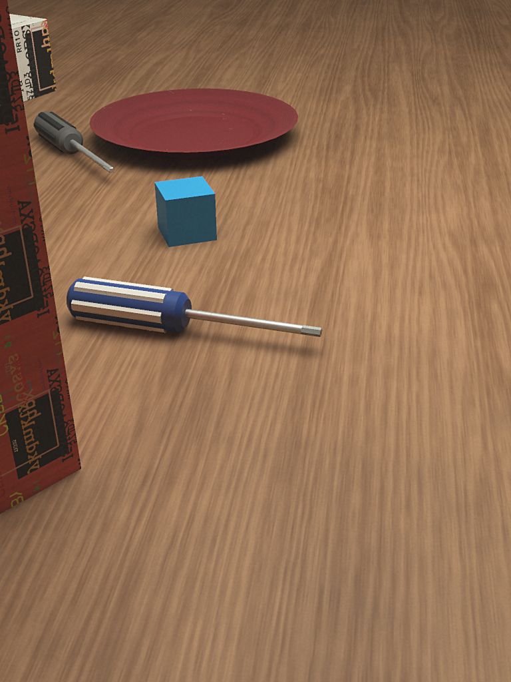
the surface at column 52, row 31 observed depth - 107.1 centimeters
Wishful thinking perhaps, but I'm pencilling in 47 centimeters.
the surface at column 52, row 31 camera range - 107.1 centimeters
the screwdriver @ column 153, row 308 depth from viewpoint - 43.1 centimeters
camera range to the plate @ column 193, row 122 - 73.5 centimeters
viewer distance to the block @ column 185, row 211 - 52.2 centimeters
